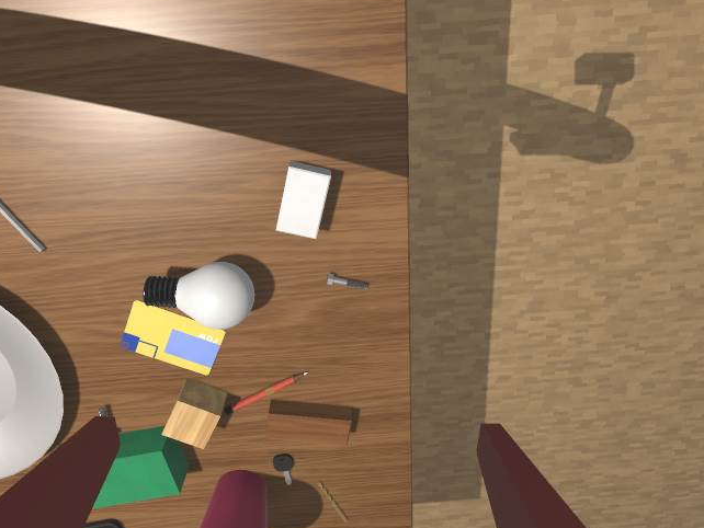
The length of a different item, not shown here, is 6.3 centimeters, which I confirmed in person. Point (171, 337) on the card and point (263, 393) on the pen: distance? roughly 10.3 centimeters
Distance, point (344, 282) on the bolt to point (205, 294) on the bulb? roughly 12 centimeters
